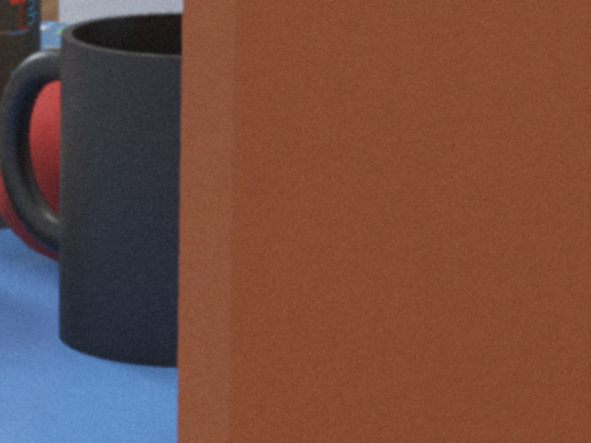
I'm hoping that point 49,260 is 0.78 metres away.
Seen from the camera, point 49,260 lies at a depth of 1.22 metres.
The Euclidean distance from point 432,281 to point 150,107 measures 0.45 metres.
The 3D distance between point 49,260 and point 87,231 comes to 0.12 metres.
